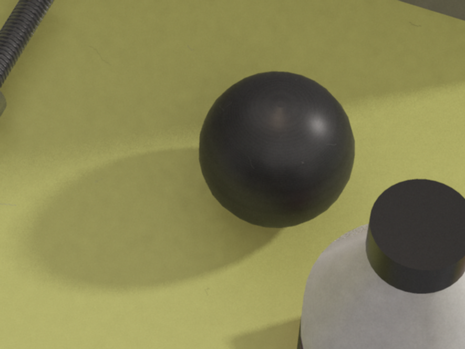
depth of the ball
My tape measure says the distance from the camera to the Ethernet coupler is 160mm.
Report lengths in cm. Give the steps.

Actual size ≈ 5.5 cm
Edges: (199, 149), (354, 149)
Size in pixels = 354 - 199 = 155 px
Focal length ≈ 1910 px
Depth = focal length · actual size / size in pixels = 1910 · 5.5 / 155 = 67.8 cm
